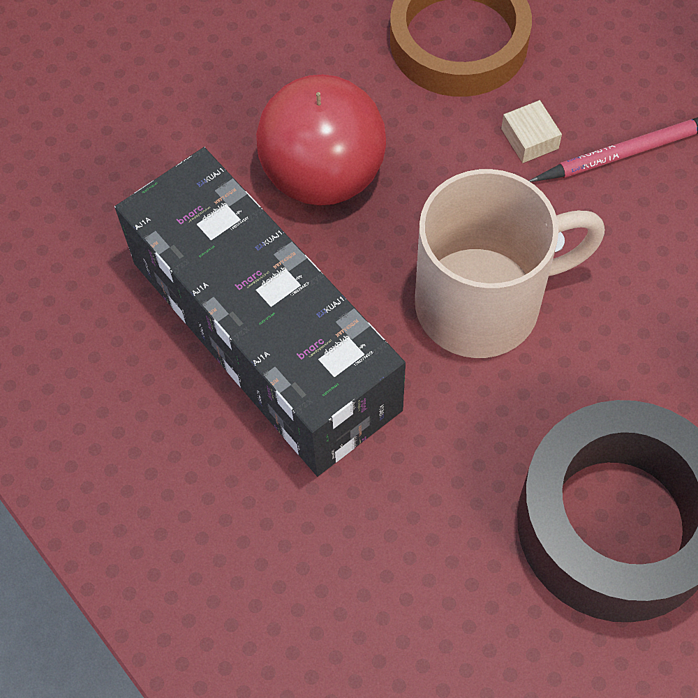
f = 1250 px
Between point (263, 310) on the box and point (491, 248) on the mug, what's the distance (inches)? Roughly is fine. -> 7
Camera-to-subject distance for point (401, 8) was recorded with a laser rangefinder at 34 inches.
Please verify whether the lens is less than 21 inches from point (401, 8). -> no
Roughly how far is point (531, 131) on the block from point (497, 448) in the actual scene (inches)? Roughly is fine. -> 9
